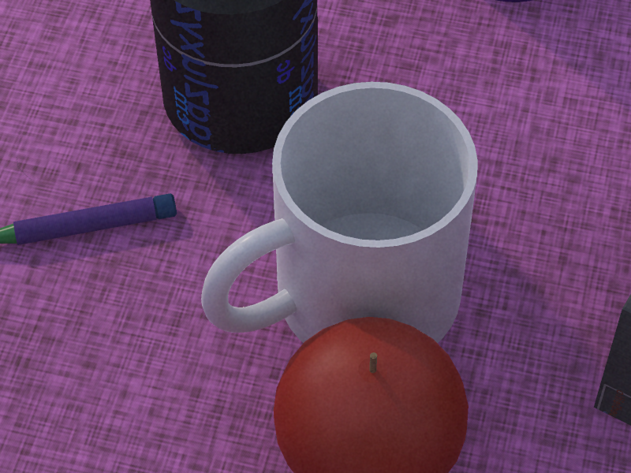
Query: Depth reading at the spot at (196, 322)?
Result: approx. 668 mm
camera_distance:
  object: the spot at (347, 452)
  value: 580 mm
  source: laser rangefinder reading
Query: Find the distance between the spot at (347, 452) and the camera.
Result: 580 mm
